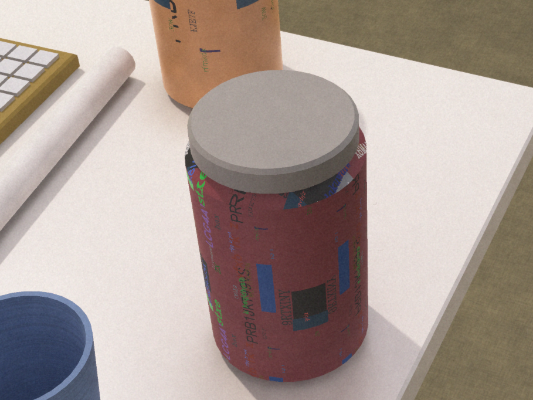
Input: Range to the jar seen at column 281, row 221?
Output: Its depth is about 46.7 cm.
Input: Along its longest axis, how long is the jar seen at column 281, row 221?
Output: 16.5 cm.
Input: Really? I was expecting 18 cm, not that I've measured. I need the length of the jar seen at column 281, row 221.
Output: 16.5 cm end to end.
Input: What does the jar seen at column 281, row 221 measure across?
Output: 8.5 cm
